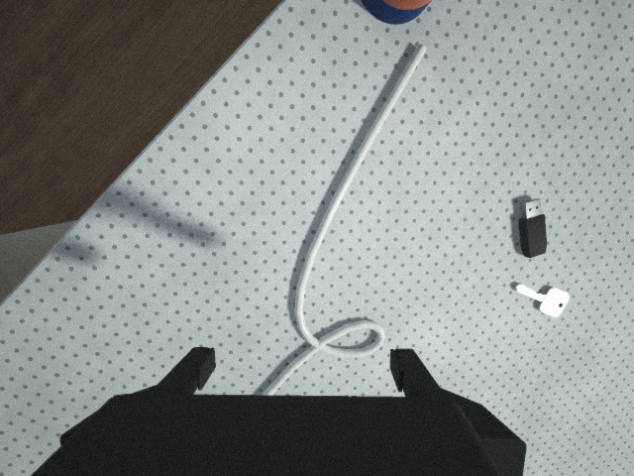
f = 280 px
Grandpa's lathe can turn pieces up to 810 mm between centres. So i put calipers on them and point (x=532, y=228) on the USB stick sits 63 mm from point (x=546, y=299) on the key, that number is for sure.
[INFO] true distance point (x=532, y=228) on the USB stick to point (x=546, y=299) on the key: 63 mm.
